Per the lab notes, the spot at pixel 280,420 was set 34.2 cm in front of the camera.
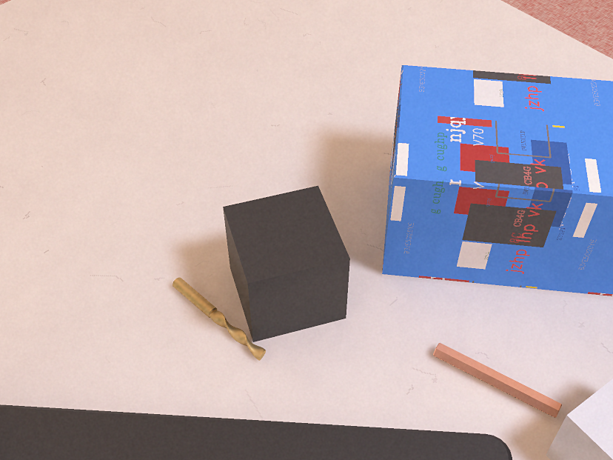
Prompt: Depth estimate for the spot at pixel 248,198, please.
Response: Roughly 42.6 cm

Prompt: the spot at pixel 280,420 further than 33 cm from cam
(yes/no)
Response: Yes

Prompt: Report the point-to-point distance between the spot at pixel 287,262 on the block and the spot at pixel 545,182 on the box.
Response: Roughly 11.5 cm

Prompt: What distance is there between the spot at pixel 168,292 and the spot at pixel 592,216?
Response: Roughly 19.9 cm

